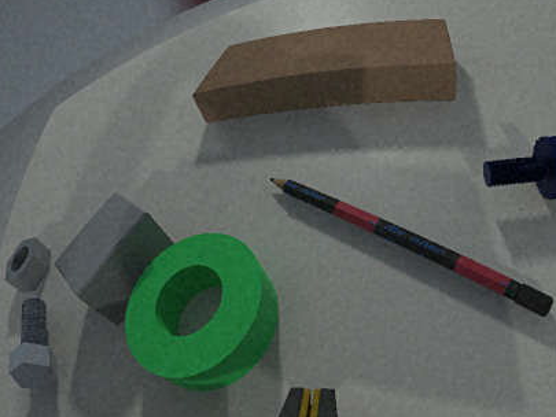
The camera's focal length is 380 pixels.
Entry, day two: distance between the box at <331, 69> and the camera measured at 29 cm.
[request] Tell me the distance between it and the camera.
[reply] 29 cm
